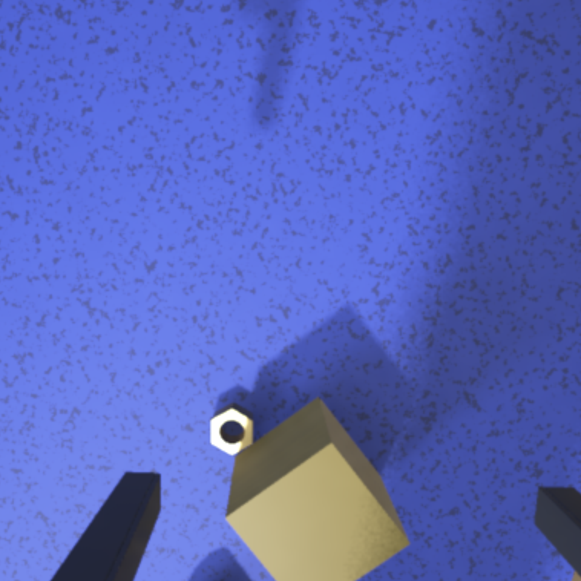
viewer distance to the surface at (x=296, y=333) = 22.9 cm.
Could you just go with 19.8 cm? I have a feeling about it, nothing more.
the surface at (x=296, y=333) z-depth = 22.9 cm.
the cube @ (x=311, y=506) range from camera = 18.5 cm.
